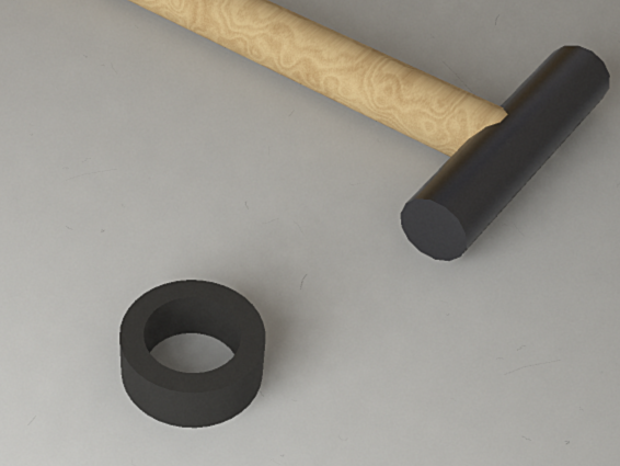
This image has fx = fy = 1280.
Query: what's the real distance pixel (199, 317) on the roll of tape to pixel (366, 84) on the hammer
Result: ~0.127 m
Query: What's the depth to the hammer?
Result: ~0.496 m
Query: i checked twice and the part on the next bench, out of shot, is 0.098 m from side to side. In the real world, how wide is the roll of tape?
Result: ~0.046 m
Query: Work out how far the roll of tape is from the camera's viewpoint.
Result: ~0.435 m
